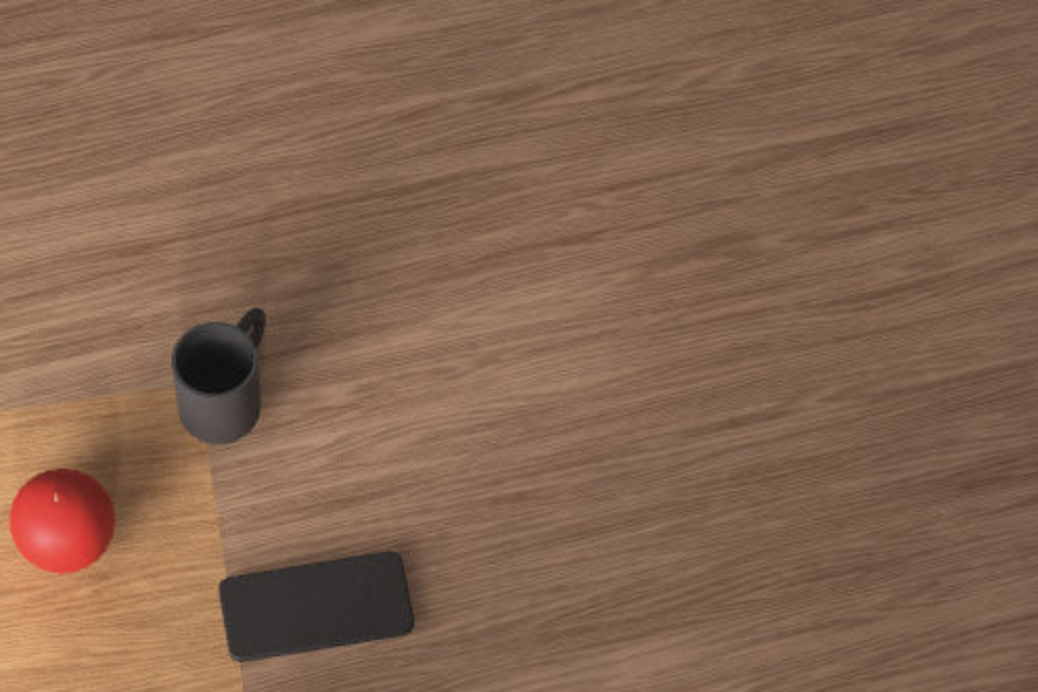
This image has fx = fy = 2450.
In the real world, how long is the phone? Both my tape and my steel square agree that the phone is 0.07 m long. 0.07 m
